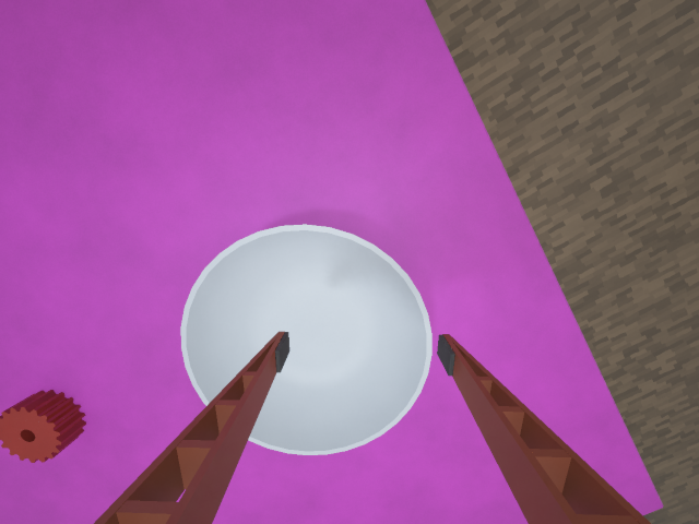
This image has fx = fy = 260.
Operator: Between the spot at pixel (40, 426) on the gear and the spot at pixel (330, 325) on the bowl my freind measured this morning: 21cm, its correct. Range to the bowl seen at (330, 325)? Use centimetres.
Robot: 18cm
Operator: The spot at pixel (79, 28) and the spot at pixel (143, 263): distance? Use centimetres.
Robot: 14cm
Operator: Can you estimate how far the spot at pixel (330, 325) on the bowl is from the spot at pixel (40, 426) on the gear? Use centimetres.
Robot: 21cm
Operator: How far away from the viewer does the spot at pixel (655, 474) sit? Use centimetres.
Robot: 125cm
